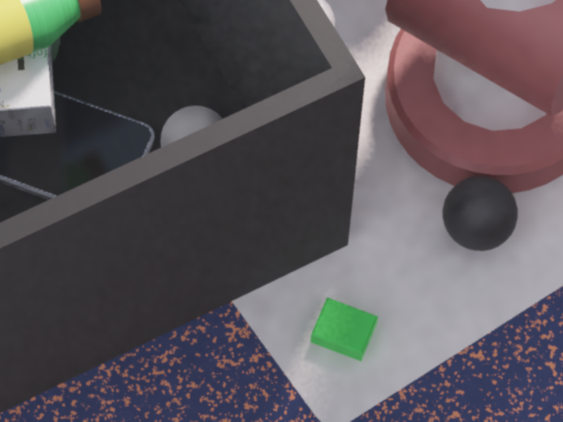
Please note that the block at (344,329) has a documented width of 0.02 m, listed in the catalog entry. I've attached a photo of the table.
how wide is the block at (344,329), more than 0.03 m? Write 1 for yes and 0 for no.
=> 0
